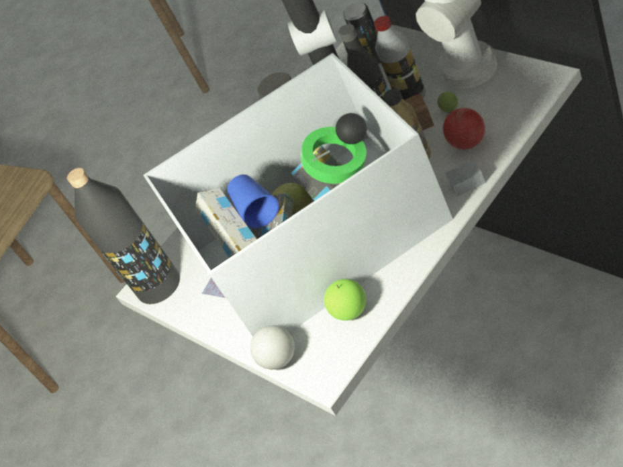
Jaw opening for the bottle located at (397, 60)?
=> Around 0.06 m.
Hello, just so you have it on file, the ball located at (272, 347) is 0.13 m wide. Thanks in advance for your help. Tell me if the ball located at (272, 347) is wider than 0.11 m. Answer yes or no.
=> Yes.
